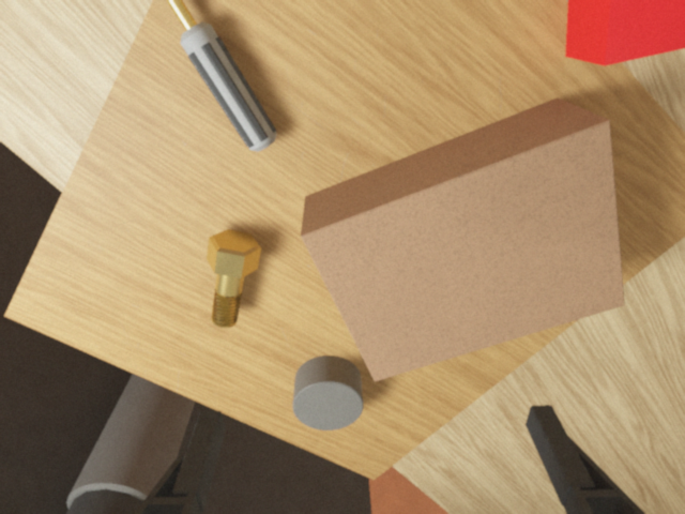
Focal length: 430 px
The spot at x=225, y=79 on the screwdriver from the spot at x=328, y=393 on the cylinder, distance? 24.4 cm.
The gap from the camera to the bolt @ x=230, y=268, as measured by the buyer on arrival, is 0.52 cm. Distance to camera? 0.52 cm can't be right. It looks like about 29.2 cm.
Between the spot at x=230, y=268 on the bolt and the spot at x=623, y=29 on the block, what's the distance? 25.7 cm.
